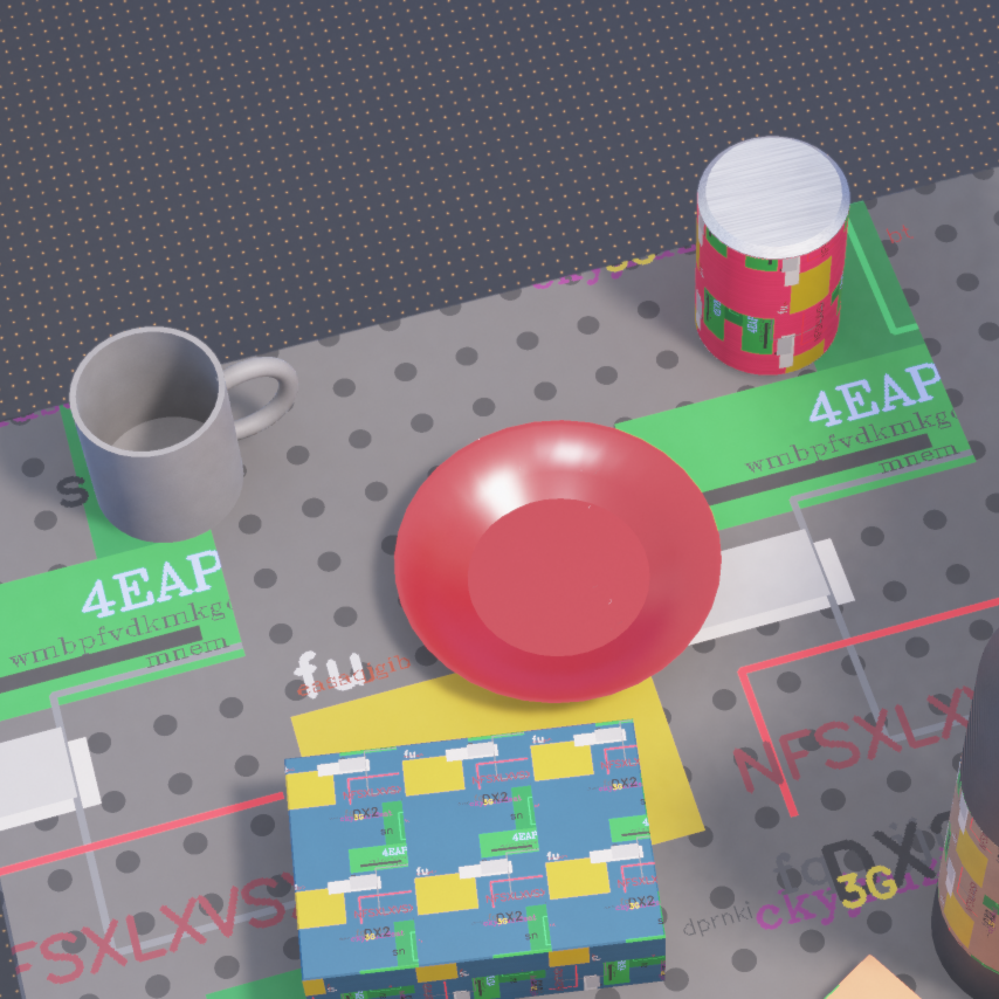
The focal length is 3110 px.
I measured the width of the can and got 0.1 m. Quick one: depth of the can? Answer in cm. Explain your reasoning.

Physical size ≈ 10.0 cm (as stated)
Edge pixels: (697, 254), (844, 258)
Size in the image = √((844 − 697)² + (258 − 254)²) = 147 px
Distance = focal length × physical size / size in the image = 3110 × 10.0 / 147 = 211.6 cm
